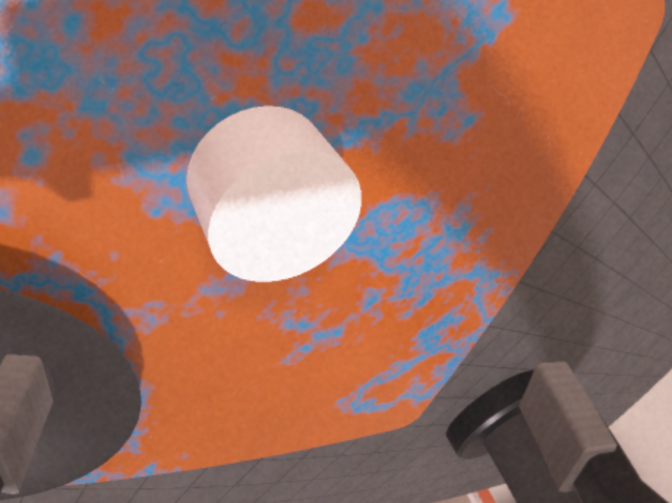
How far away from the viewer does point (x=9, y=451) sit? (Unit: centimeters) 6.5 centimeters
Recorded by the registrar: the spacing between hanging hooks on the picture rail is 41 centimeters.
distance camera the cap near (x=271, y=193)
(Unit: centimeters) 12.9 centimeters
